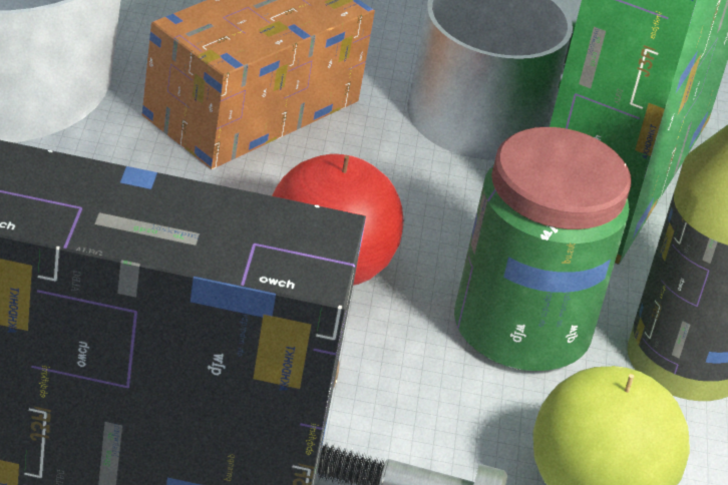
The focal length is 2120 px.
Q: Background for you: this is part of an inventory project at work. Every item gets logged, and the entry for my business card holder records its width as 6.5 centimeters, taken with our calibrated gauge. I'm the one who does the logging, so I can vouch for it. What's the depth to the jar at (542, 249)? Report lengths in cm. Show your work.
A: Actual span ≈ 7.6 cm
Opposite edges: (472, 231), (613, 266)
Span in pixels = √((613 - 472)² + (266 - 231)²) = 145 px
Depth = focal length × actual span / span in pixels = 2120 × 7.6 / 145 = 111.1 cm
